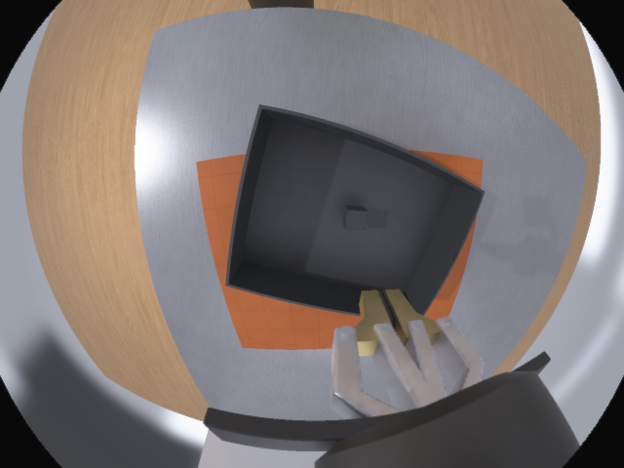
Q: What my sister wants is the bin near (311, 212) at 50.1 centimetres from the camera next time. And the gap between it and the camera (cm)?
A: 21.2 centimeters
